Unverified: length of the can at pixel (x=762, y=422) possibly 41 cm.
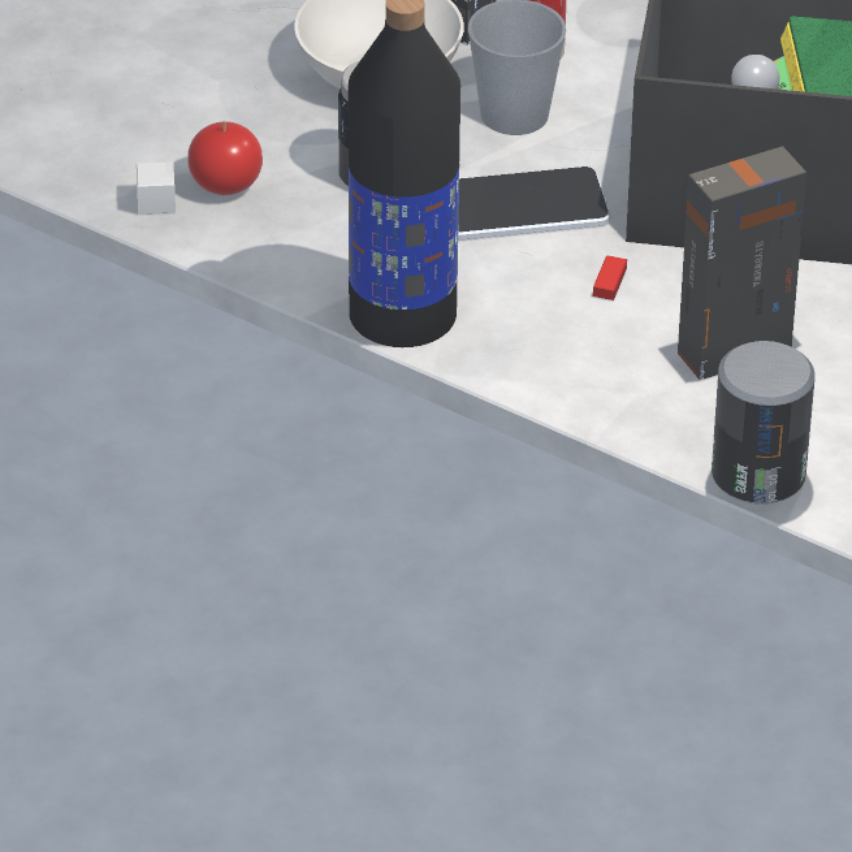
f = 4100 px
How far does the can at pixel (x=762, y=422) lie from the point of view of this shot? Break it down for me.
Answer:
Actual size ≈ 12.6 cm
Edges: (755, 502), (769, 341)
Size in the image = √((769 − 755)² + (502 − 341)²) = 162 px
Depth = focal length × actual size / size in the image = 4100 × 12.6 / 162 = 318.9 cm
